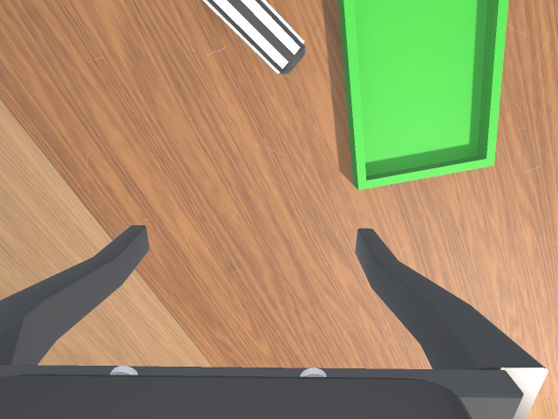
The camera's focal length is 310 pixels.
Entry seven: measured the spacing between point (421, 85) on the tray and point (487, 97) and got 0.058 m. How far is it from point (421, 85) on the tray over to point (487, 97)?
0.058 m

